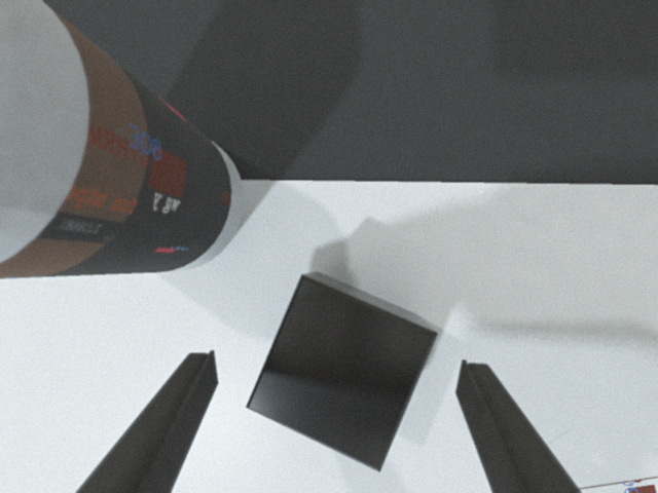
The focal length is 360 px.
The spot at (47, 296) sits 16.4 cm from the camera.
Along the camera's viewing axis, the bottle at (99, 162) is 7.2 cm out.
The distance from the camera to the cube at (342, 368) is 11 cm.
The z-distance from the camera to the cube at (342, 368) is 11 cm.
